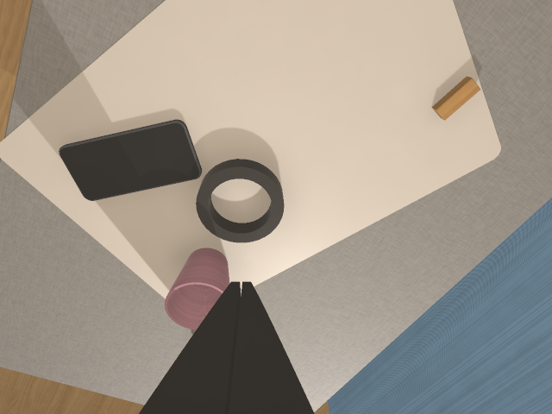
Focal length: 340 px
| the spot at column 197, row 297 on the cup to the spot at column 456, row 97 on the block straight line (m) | 0.4 |
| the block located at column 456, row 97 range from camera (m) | 0.36 |
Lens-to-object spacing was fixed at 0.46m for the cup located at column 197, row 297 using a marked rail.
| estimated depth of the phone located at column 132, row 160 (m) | 0.39 |
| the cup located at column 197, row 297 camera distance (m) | 0.46 |
